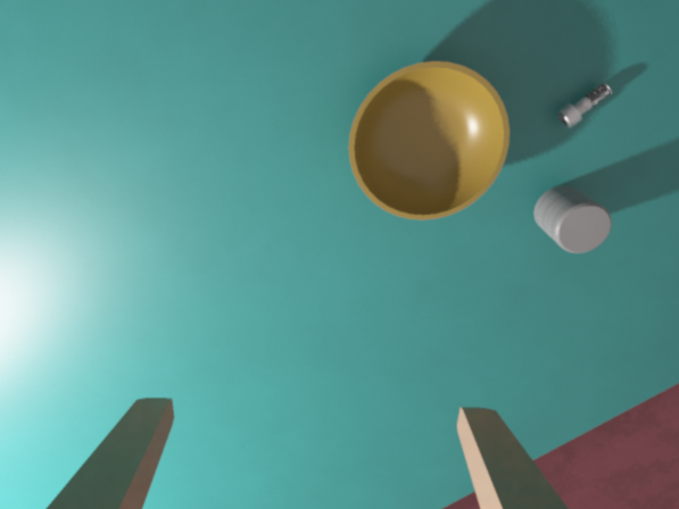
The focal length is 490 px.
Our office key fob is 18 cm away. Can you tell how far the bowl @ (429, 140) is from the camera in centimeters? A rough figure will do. Around 29 cm
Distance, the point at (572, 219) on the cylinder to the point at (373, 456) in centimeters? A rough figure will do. Around 25 cm
